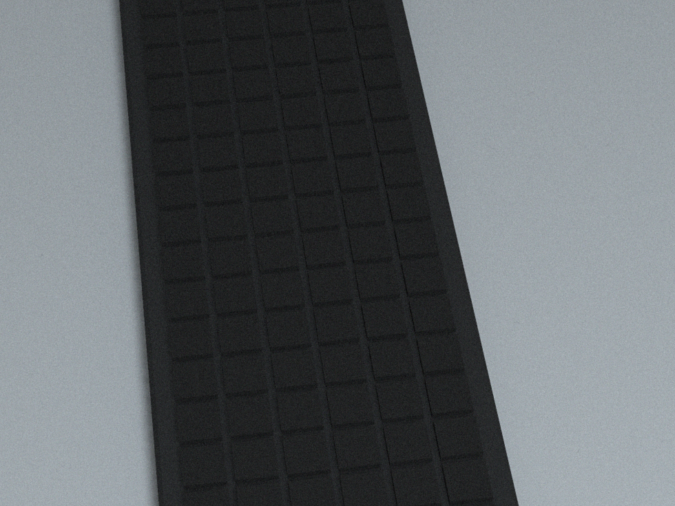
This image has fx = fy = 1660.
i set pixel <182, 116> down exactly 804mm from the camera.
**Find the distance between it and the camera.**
The answer is 804mm.

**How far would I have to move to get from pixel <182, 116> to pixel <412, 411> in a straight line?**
I get 199mm.

